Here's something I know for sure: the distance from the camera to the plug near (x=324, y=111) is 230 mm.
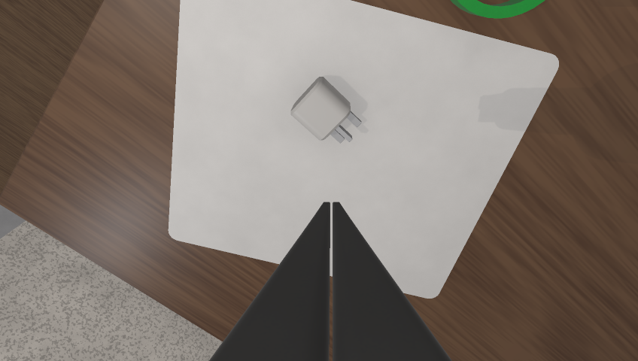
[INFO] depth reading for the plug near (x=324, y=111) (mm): 230
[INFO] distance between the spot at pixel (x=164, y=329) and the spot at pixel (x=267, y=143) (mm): 343
